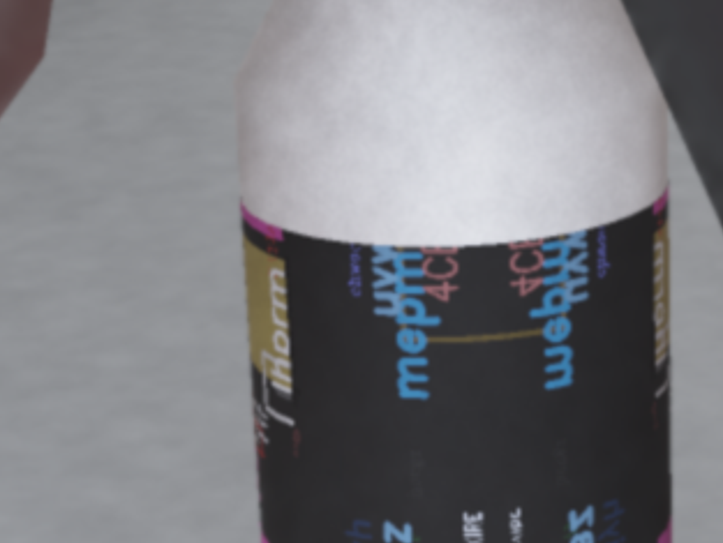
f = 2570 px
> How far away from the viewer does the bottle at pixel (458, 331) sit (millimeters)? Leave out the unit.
363
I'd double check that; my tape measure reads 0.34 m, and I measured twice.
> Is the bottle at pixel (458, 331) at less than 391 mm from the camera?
yes
